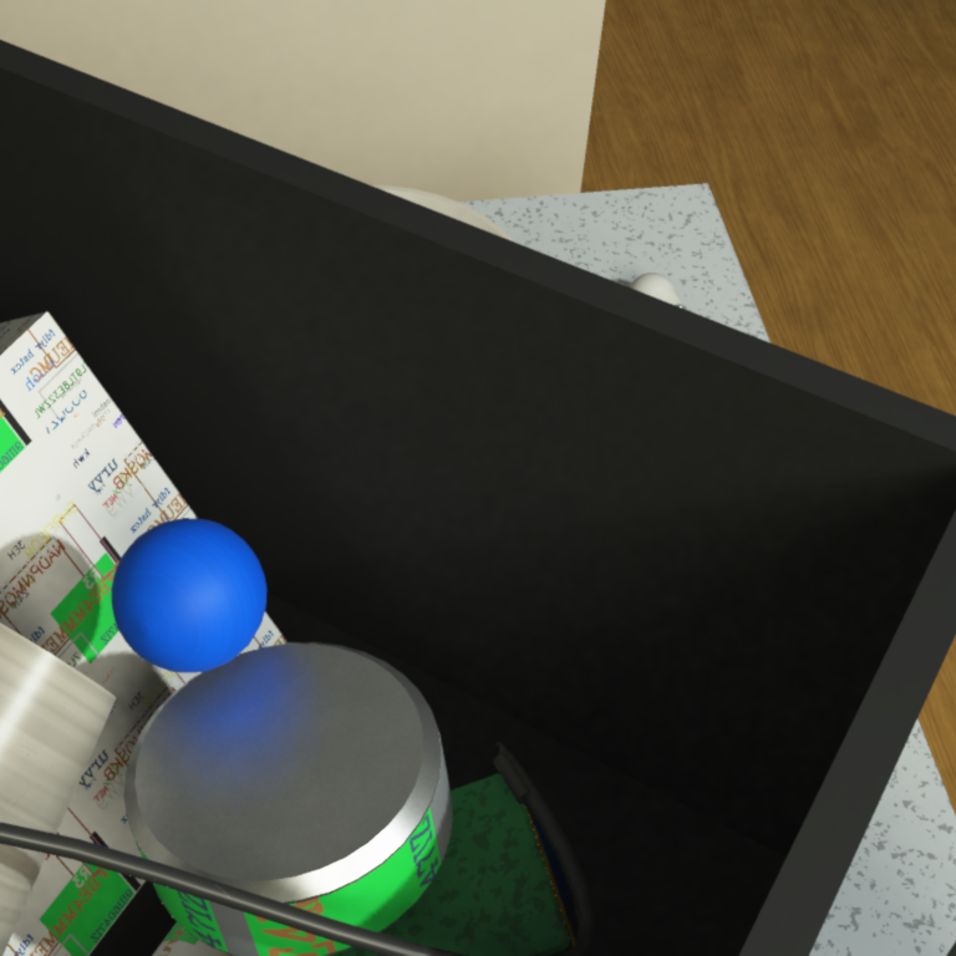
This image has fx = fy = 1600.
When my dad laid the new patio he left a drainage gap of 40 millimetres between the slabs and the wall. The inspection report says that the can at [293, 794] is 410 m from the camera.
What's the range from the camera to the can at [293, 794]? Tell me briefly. About 410 millimetres, going by the photo. Is 410 m a typo?
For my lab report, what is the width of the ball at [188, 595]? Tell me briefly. About 42 millimetres across.
